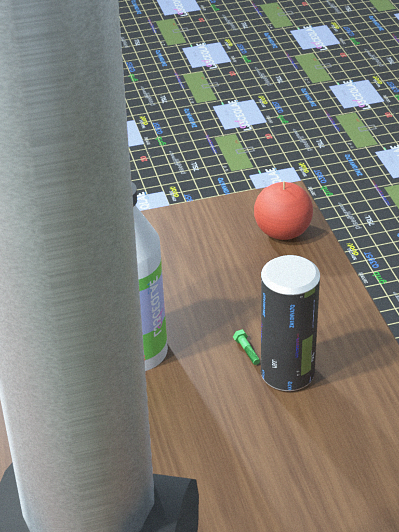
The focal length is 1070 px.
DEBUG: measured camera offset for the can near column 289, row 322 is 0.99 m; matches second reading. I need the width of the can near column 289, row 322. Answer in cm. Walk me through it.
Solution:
Distance = 99.0 cm (your figure)
Endpoints: (261, 322), (317, 323)
Size in pixels = sqrt((317 - 261)^2 + (323 - 322)^2) = 56 px
True size = distance * size in pixels / focal length = 99.0 * 56 / 1070 = 5.2 cm
